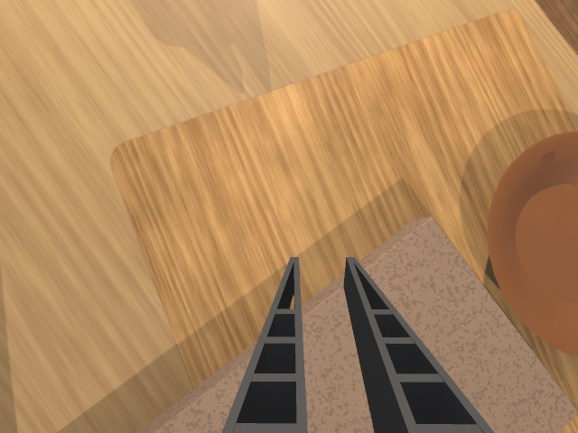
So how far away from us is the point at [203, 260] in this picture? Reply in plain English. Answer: In camera coordinates, the point at [203, 260] has a depth of 19.1 centimeters.
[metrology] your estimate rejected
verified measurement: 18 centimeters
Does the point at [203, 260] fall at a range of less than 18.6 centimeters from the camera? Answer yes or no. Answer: Yes
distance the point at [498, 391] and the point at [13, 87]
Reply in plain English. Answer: The direct distance between the point at [498, 391] and the point at [13, 87] works out to 32.2 centimeters.
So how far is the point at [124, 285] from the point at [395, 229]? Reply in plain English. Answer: As the crow flies, the point at [124, 285] to the point at [395, 229] is 16.4 centimeters.
